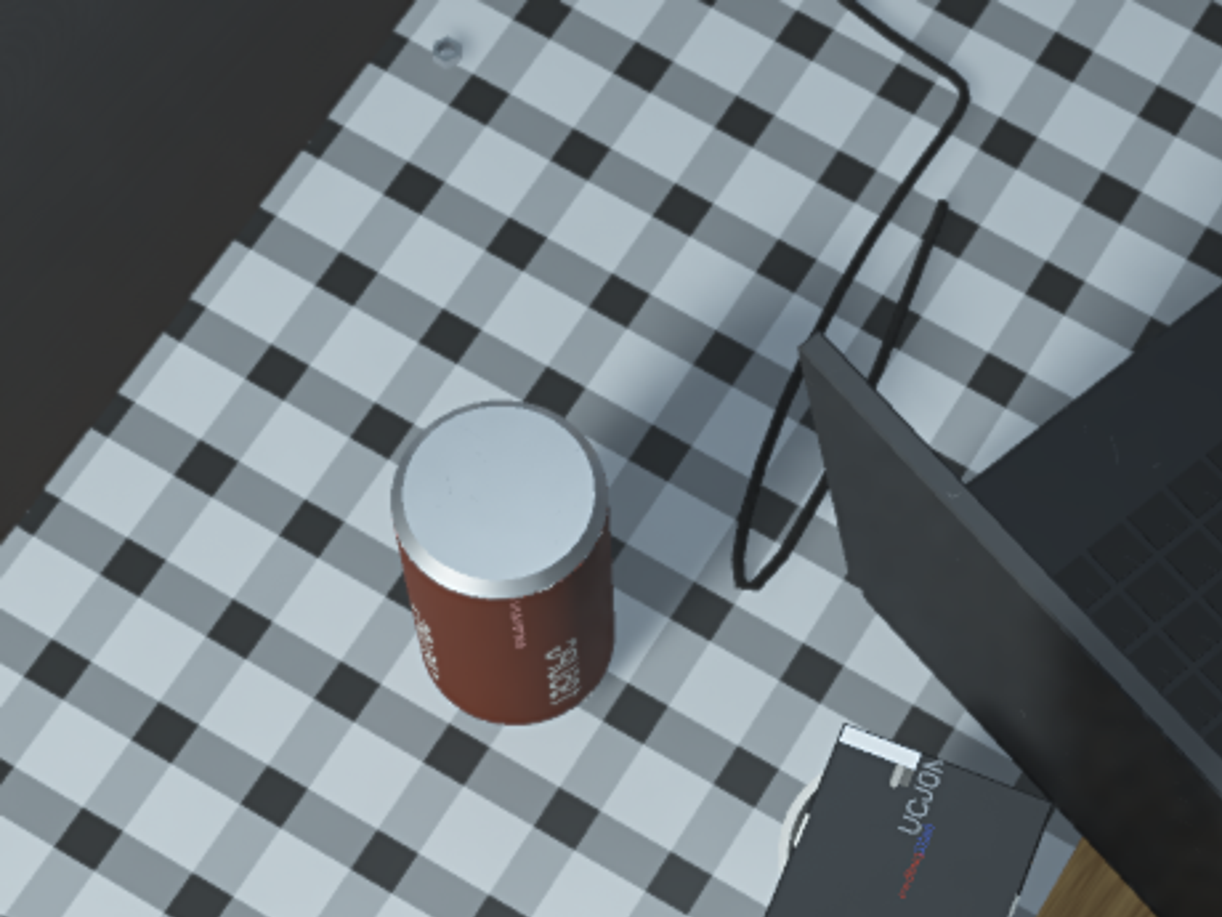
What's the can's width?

63mm

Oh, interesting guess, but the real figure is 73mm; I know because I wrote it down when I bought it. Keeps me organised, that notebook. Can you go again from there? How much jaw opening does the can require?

73mm

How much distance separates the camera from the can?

1040mm

